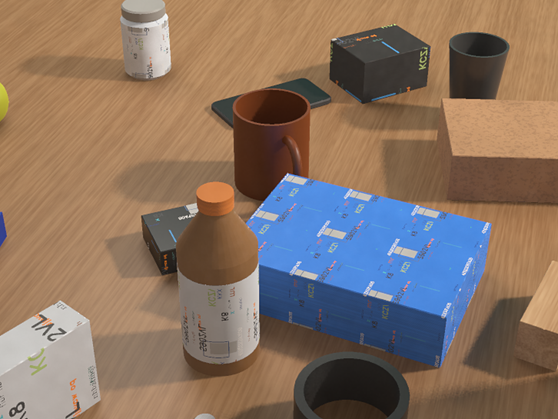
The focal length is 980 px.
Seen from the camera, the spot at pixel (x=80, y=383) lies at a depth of 79.6 cm.
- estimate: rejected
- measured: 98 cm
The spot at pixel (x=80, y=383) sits 98 cm from the camera.
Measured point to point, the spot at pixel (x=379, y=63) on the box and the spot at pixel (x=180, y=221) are 48 cm apart.
